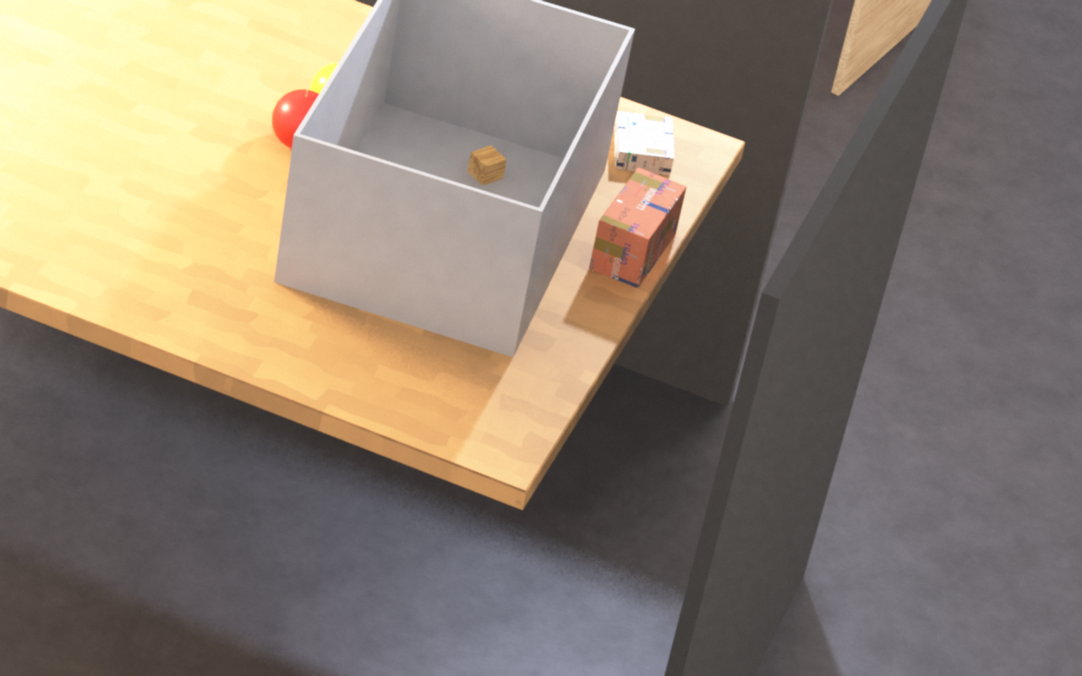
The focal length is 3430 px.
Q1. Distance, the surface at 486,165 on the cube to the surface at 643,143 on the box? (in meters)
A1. 0.22 m.

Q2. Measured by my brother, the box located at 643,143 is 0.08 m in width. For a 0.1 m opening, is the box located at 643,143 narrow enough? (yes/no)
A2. Yes.

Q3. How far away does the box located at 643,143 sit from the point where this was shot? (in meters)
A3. 4.62 m.

